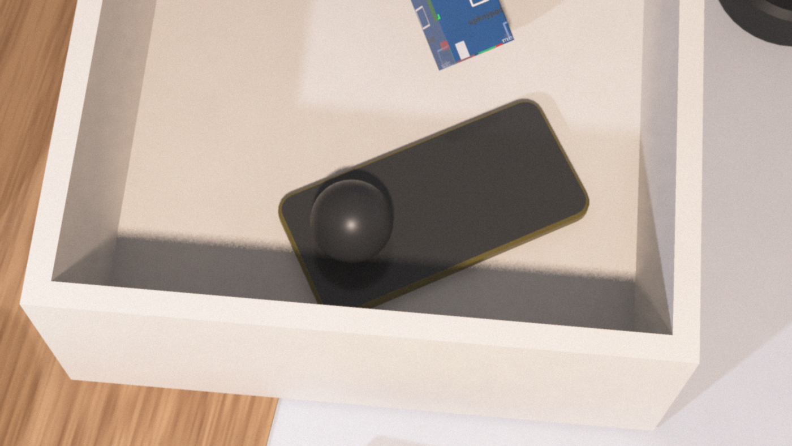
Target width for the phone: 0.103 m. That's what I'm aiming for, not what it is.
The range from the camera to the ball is 0.756 m.
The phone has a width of 0.076 m.
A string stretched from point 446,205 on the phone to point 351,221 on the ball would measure 0.069 m.
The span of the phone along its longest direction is 0.156 m.
